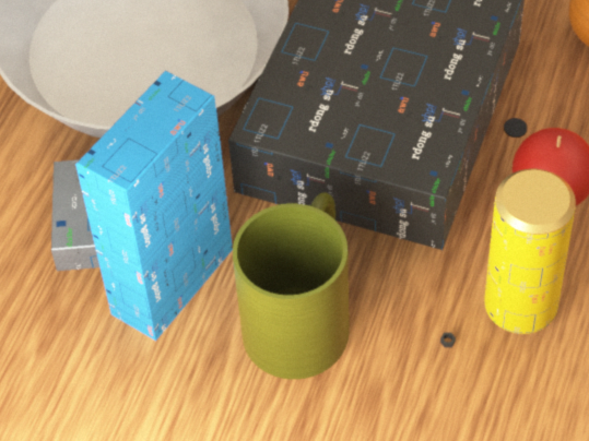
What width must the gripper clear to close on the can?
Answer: My estimate is 0.052 m.
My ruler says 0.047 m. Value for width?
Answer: No need to estimate: it's 0.047 m.
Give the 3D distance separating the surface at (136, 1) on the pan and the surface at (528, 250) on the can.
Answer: It comes to 0.409 m.
